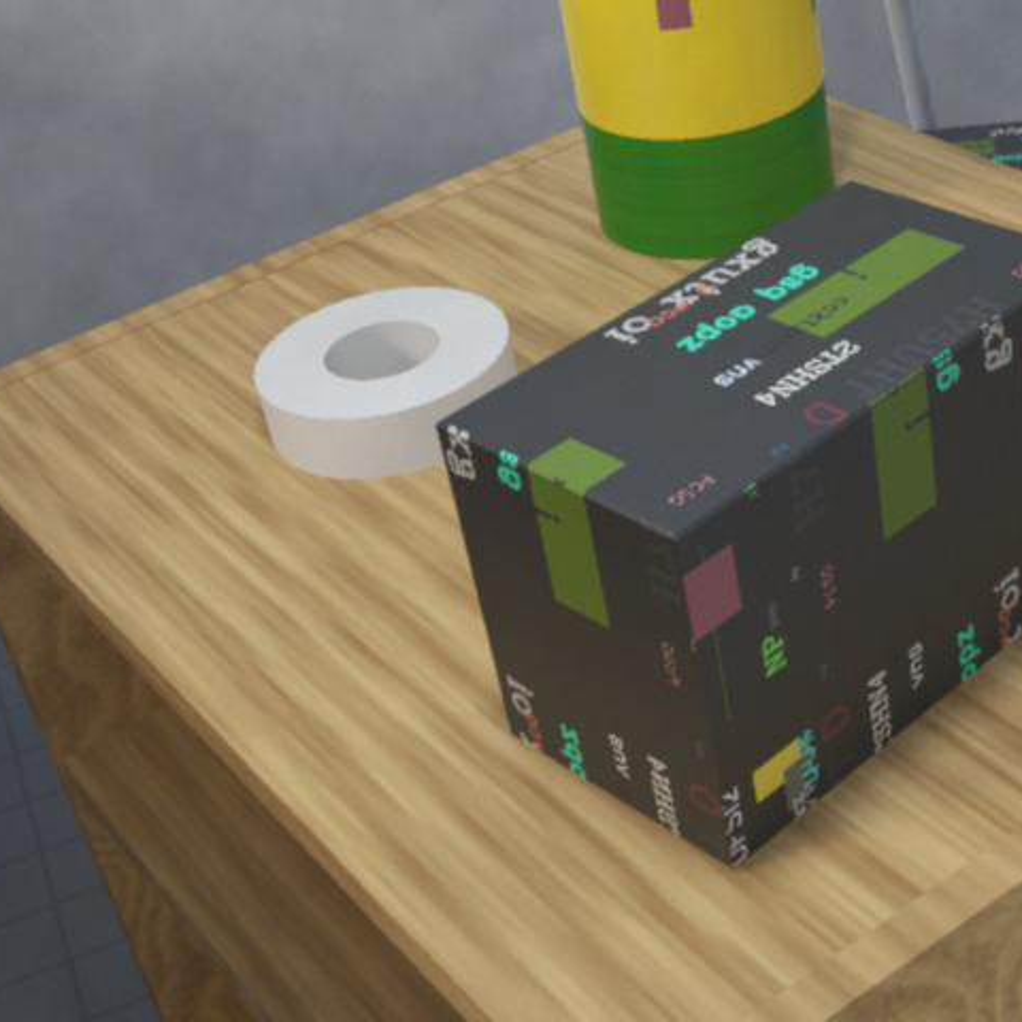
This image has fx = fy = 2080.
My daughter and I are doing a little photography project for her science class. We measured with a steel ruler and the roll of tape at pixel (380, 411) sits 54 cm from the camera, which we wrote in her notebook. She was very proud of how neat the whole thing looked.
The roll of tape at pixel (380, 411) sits 54 cm from the camera.
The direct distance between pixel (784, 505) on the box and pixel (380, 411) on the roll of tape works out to 18.7 cm.
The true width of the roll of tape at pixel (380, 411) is 6.7 cm.
